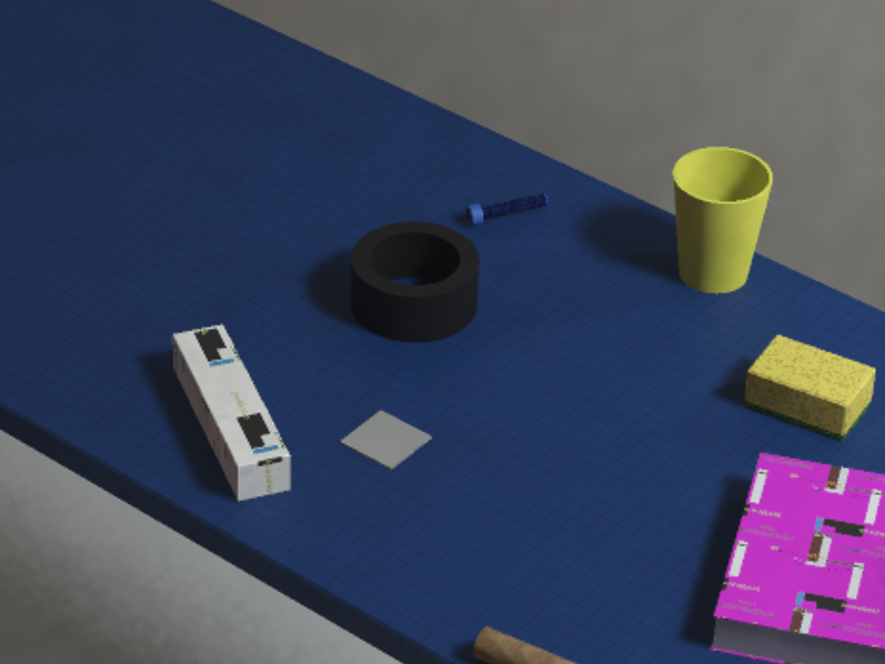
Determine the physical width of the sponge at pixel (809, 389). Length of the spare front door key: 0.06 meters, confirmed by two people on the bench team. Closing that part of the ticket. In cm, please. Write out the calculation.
Depth ~ 259.5 cm
Edges: (796, 424), (822, 351)
Size in pixels = sqrt((822 - 796)**2 + (424 - 351)**2) = 77 px
Focal length ~ 3200 px
Actual size = depth * size in pixels / focal length = 259.5 * 77 / 3200 = 6.2 cm
